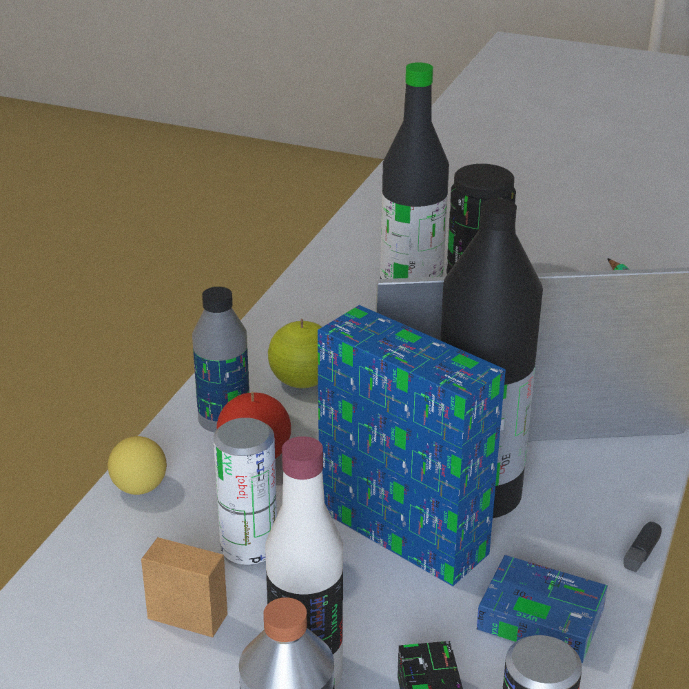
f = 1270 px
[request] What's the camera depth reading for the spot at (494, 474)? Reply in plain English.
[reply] It's roughly 111.6 cm from the lens.
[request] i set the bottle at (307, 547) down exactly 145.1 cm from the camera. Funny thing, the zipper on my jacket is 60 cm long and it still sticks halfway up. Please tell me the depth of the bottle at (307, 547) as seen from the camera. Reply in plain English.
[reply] It's 145.1 cm away.
